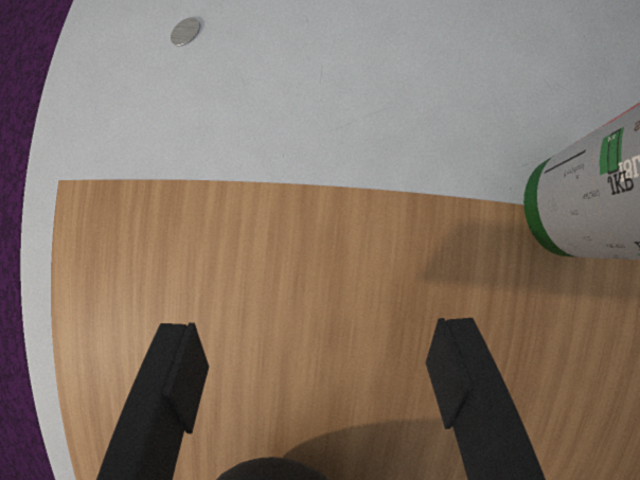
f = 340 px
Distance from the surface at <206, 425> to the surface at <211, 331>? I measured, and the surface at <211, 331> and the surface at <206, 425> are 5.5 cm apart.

5.5 cm

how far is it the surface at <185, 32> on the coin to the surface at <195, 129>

6.7 cm

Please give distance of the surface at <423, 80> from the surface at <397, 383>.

13.6 cm

